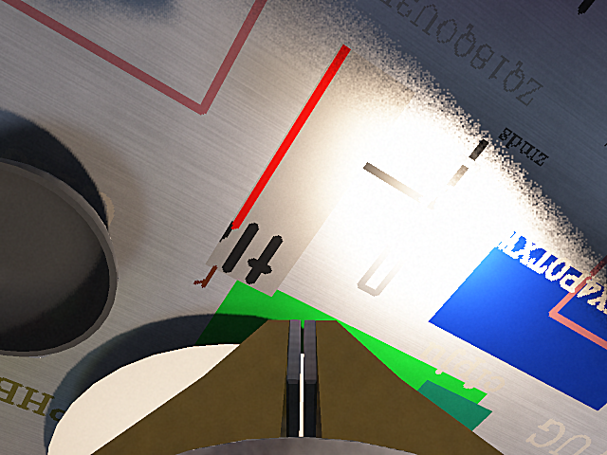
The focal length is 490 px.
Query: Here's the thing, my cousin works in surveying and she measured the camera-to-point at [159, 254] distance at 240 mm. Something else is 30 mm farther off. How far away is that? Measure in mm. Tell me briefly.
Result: Going by the figure you gave, it's 270 mm.
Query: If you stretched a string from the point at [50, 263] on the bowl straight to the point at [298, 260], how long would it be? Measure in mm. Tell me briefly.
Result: It comes to 119 mm.
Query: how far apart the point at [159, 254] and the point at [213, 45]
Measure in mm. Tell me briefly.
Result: I get 102 mm.
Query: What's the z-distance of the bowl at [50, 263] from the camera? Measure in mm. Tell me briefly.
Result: 236 mm.
